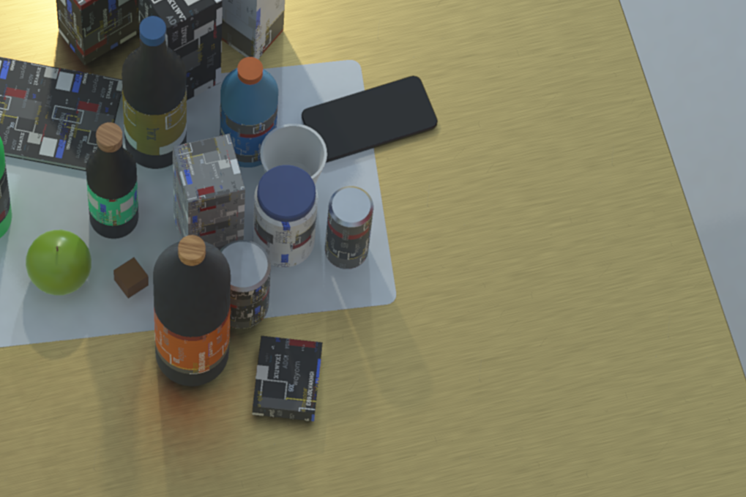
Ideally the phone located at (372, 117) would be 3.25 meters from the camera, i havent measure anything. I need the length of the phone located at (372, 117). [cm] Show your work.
Depth ≈ 396.4 cm
Endpoints: (319, 134), (429, 100)
Span in pixels = sqrt((429 - 319)^2 + (134 - 100)^2) = 115 px
Focal length ≈ 3220 px
True span = depth * span in pixels / focal length = 396.4 * 115 / 3220 = 14.2 cm
